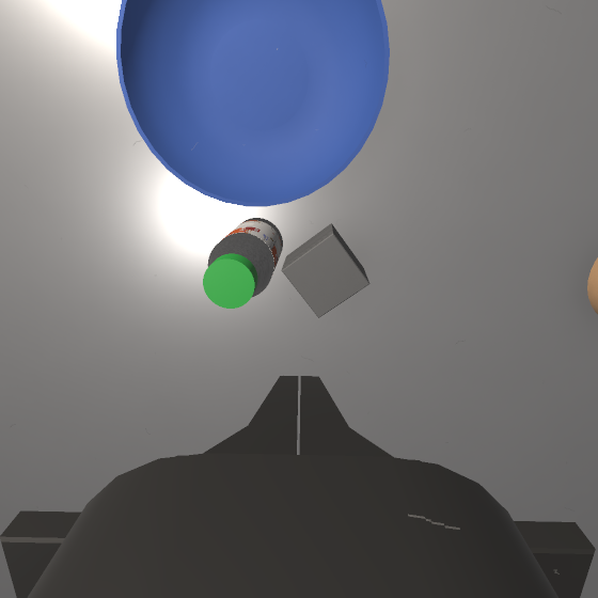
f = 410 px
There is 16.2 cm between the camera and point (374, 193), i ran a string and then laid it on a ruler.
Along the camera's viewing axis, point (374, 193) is 16.2 cm out.
